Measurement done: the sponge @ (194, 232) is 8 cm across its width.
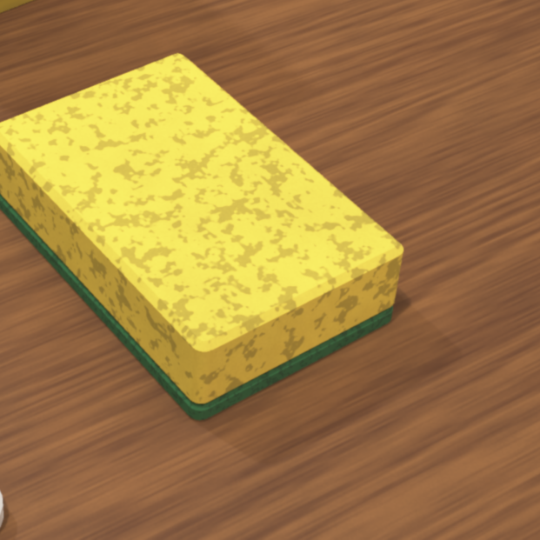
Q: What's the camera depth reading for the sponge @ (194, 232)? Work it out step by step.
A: True span = 8.0 cm (as stated)
Edge pixels: (95, 311), (282, 141)
Span in the image = sqrt((282 - 95)^2 + (311 - 141)^2) = 253 px
Focal length: about 1590 px
Distance from the camera = focal length * true span / span in the image = 1590 * 8.0 / 253 = 50.3 cm
